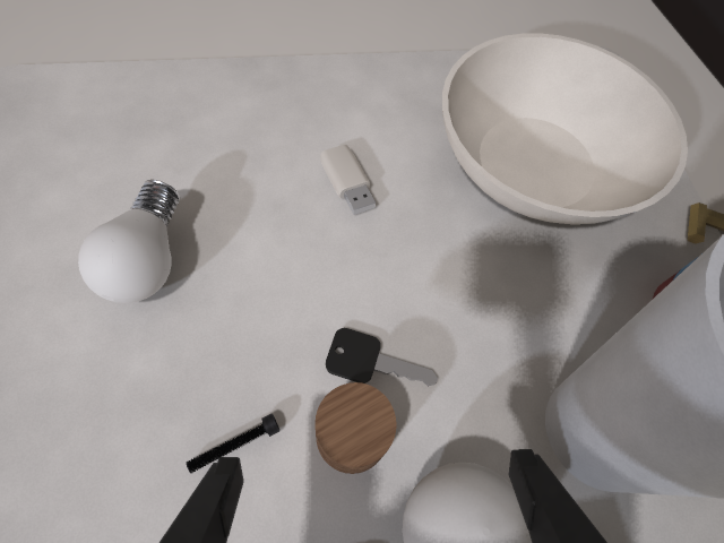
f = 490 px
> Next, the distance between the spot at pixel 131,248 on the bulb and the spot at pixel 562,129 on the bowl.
232 mm
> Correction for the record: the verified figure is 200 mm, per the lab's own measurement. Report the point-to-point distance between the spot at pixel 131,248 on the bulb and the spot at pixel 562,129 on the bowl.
200 mm
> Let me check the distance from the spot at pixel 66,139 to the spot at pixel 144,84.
46 mm
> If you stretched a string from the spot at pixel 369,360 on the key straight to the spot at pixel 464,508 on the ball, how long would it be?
63 mm
